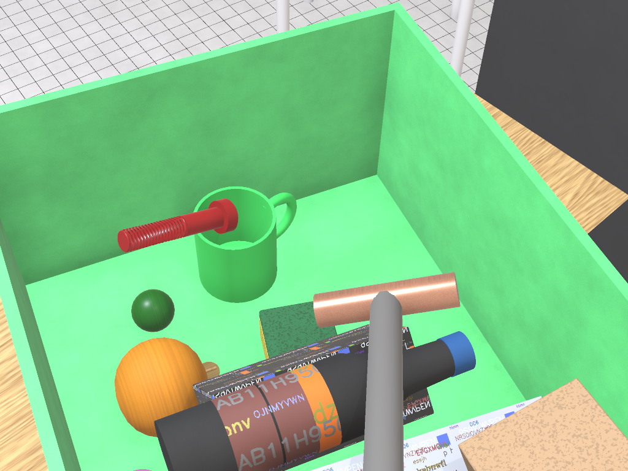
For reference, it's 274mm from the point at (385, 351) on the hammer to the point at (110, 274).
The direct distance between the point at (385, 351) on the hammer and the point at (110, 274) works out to 274mm.
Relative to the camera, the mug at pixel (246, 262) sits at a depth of 620mm.
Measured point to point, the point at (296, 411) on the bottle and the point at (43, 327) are 257mm apart.
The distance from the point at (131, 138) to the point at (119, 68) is 1063mm.
